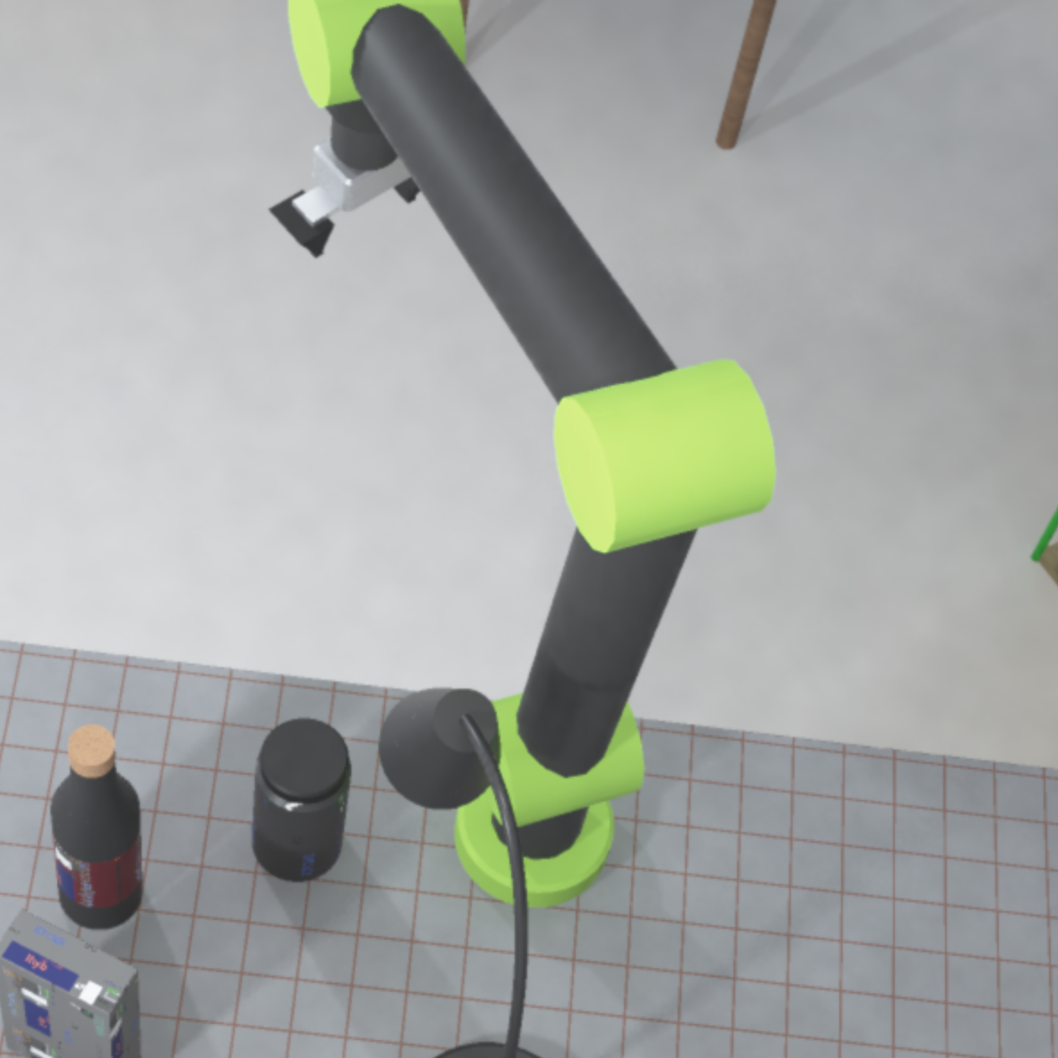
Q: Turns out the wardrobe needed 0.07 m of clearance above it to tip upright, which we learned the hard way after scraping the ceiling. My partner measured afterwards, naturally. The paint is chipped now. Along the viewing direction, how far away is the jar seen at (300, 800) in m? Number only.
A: 1.76
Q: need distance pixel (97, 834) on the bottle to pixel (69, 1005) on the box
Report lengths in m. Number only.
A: 0.12
